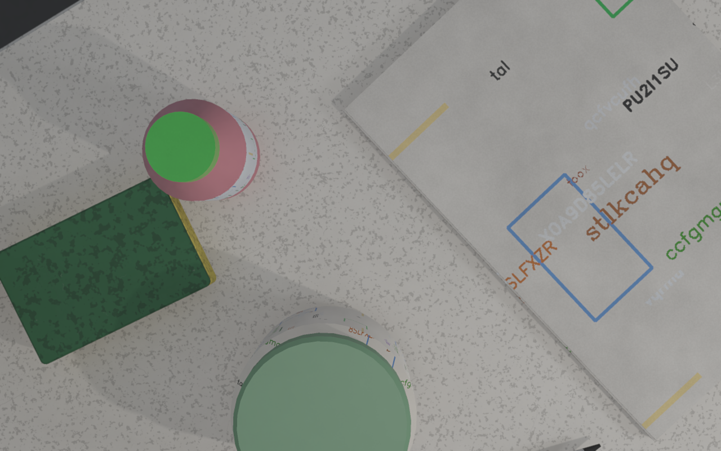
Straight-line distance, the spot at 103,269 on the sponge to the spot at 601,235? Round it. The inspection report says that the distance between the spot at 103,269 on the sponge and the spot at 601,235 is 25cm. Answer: 25cm
